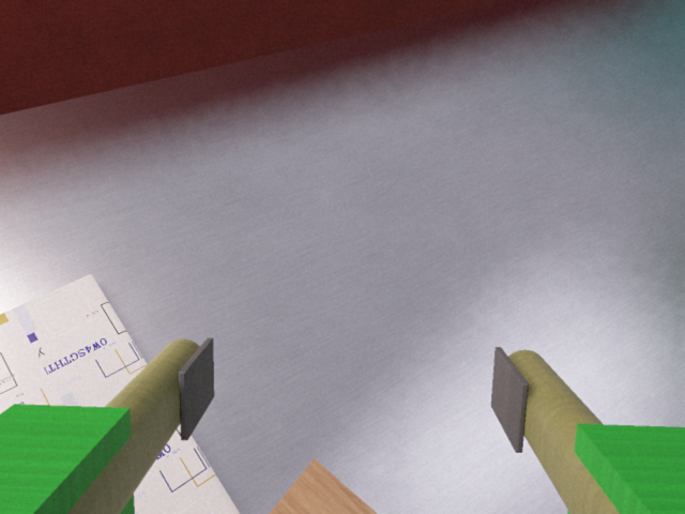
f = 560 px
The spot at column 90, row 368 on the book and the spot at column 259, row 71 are 32.4 cm apart.
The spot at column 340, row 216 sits 44.4 cm from the camera.
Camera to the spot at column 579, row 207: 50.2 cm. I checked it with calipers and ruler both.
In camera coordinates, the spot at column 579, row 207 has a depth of 50.2 cm.
